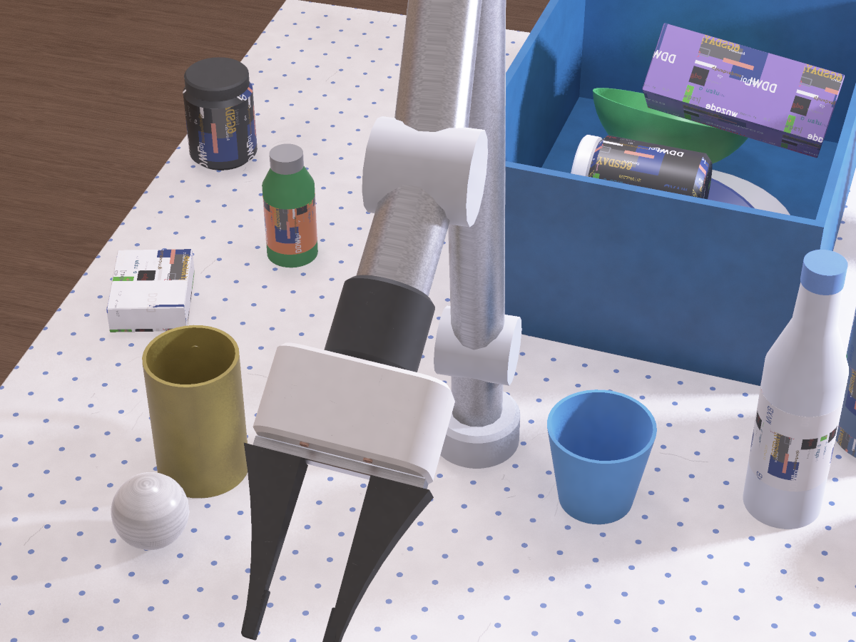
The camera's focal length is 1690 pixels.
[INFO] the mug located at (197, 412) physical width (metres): 0.07
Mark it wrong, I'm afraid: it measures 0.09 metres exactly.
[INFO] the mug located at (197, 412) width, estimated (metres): 0.09
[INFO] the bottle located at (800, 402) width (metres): 0.07
